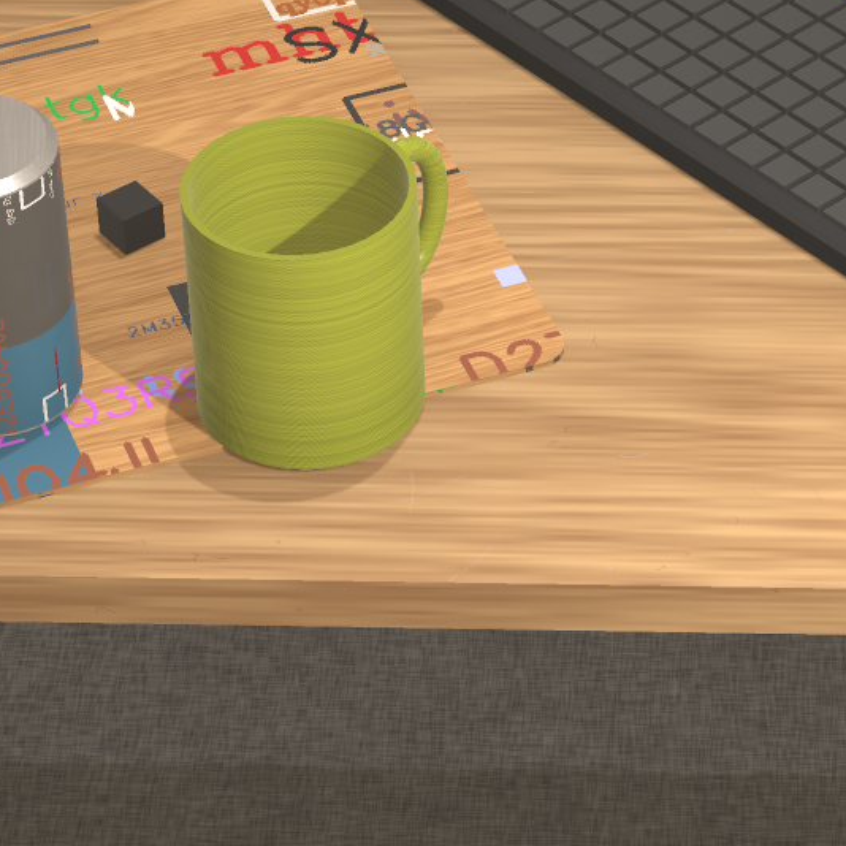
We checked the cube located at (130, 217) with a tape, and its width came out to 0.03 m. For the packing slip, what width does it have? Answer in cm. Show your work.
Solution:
Physical size ≈ 3.0 cm (as stated)
There's nothing to calculate: the width is 3.0 cm.
